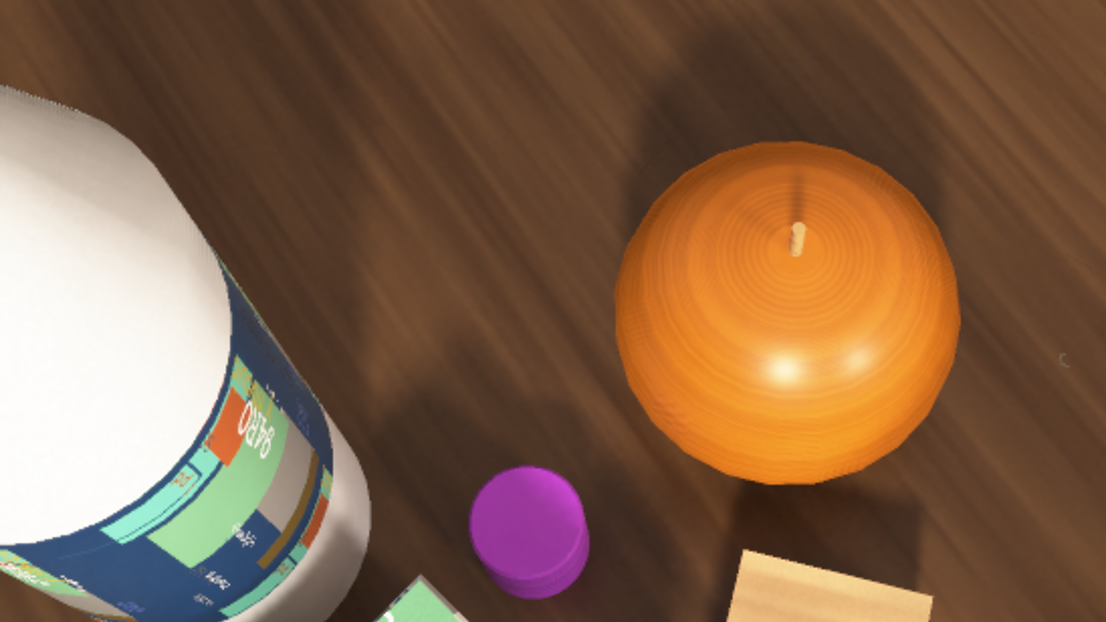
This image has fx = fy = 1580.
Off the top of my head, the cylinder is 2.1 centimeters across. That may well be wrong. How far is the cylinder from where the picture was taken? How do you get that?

True size ≈ 2.3 cm
Edge pixels: (474, 550), (582, 515)
Size in pixels = √((582 - 474)² + (550 - 515)²) = 114 px
Depth = focal length · true size / size in pixels = 1580 · 2.3 / 114 = 31.9 cm
